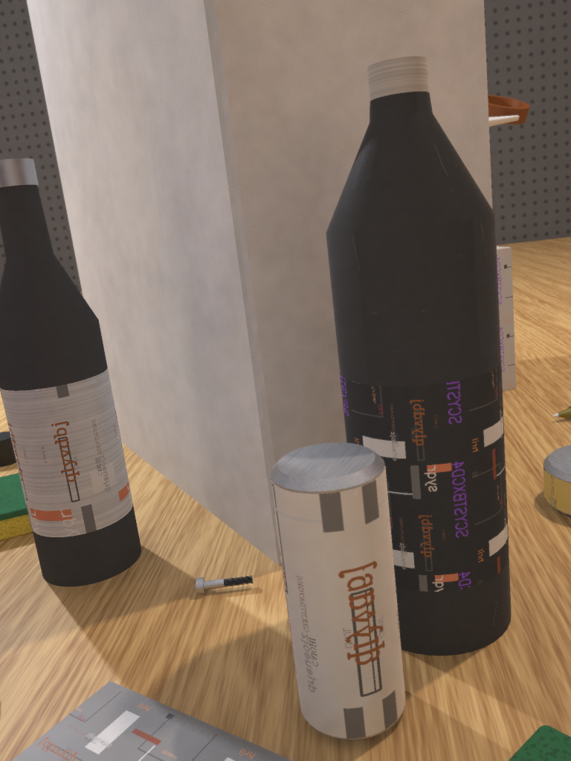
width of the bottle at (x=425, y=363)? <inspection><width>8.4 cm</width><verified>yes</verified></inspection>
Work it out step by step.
Real span = 8.4 cm (given)
So the width is 8.4 cm.
